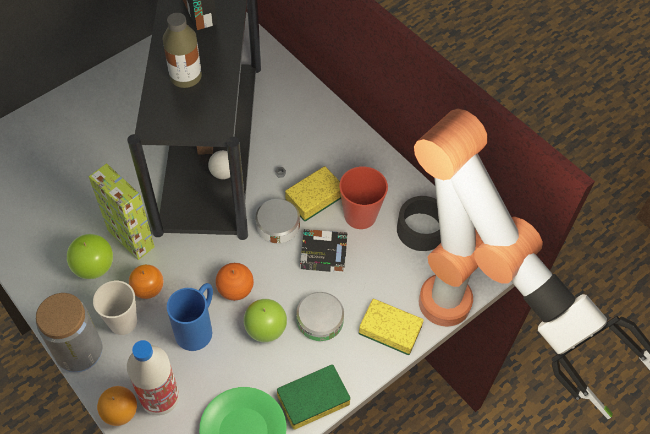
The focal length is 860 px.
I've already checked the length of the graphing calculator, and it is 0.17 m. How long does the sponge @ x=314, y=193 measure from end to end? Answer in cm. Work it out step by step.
Depth ≈ 166.4 cm
Opposite edges: (295, 205), (337, 179)
Apparent span = √((337 − 295)² + (205 − 179)²) = 49 px
Real span = depth × apparent span ÷ focal length = 166.4 × 49 ÷ 860 = 9.5 cm
